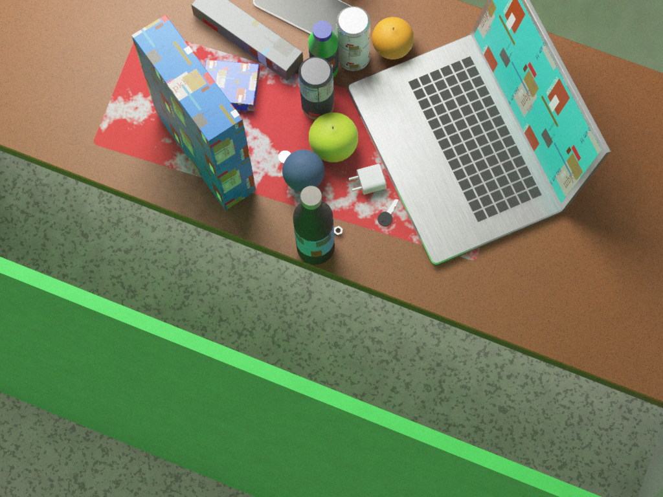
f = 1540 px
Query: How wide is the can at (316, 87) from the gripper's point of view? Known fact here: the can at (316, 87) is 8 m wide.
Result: Roughly 0.05 m. The 8 m figure must have the wrong number or unit.
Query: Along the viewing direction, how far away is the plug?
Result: ~2.43 m
